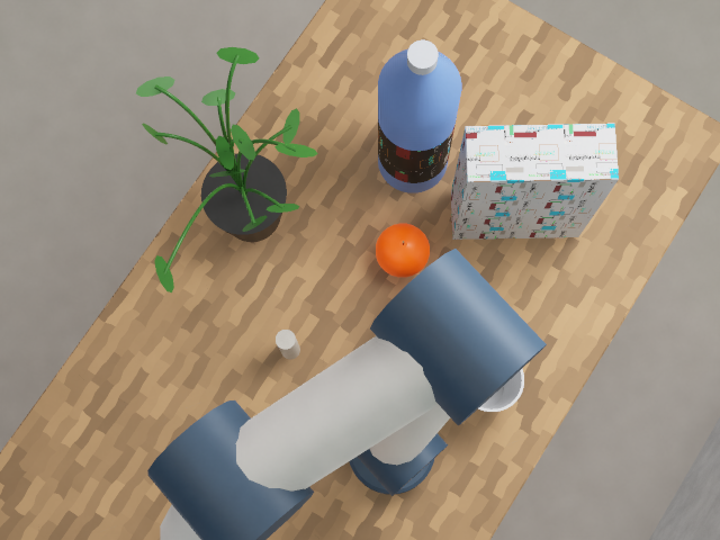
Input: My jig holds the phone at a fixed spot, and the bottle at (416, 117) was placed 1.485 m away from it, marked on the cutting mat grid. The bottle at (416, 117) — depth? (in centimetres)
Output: 148.5 cm.
